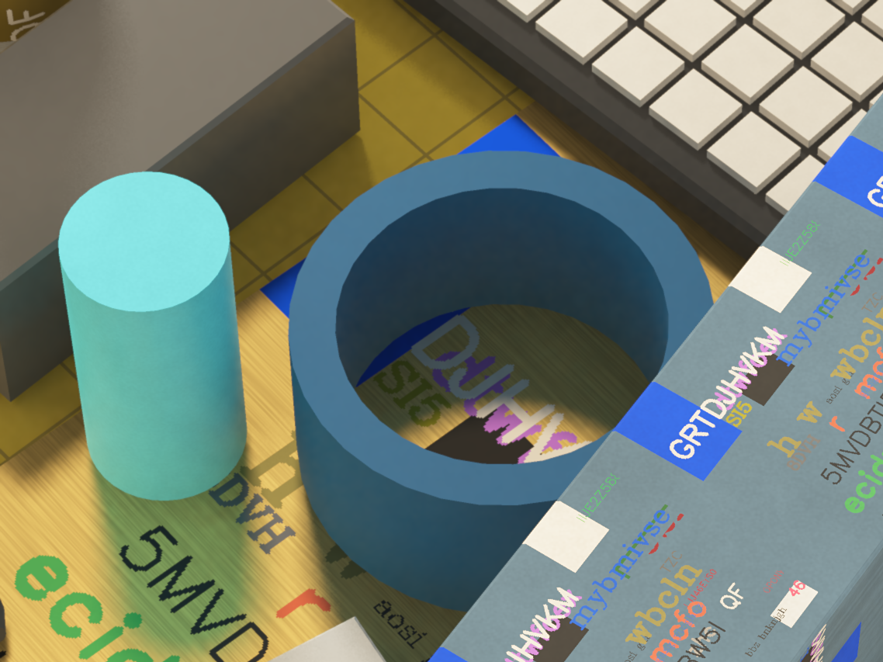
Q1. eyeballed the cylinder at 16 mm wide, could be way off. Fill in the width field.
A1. 37 mm

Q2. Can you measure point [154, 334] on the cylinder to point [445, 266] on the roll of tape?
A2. 96 mm

